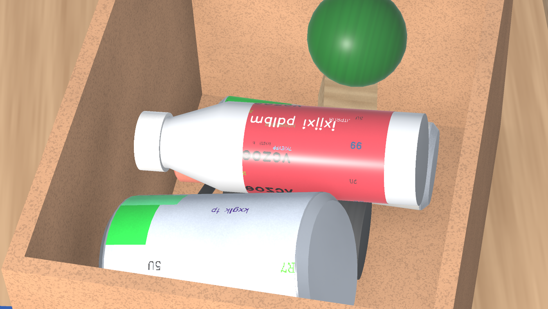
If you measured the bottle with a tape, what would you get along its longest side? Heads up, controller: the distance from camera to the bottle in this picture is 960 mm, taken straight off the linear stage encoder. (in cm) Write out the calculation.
Depth ≈ 96.0 cm (from the question)
Edges: (134, 139), (427, 160)
Apparent span = √((427 - 134)² + (160 - 139)²) = 294 px
Focal length ≈ 1720 px
True span = depth · apparent span / focal length = 96.0 · 294 / 1720 = 16.4 cm
